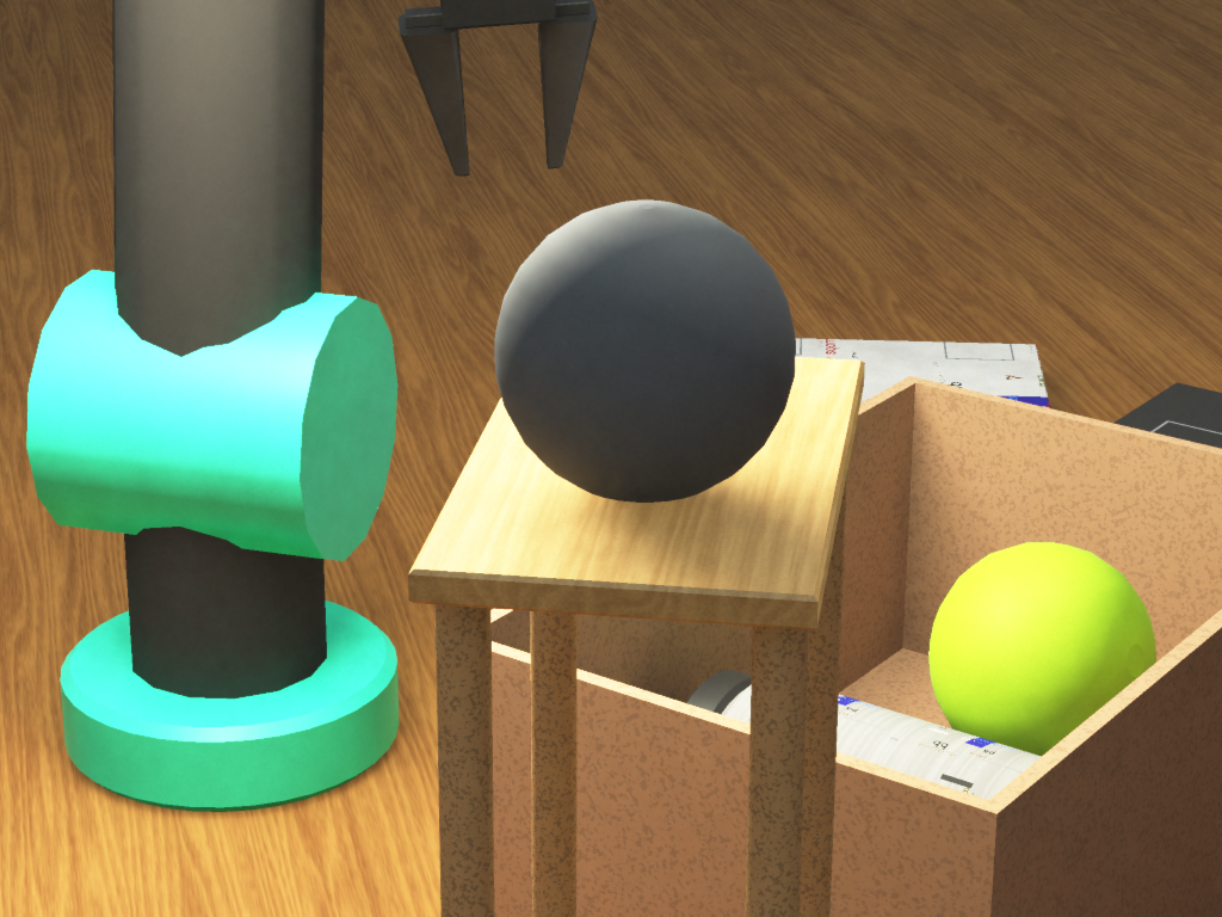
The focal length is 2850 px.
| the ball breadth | 0.065 m |
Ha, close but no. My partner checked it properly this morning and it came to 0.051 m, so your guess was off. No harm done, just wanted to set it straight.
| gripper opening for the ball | 0.051 m |
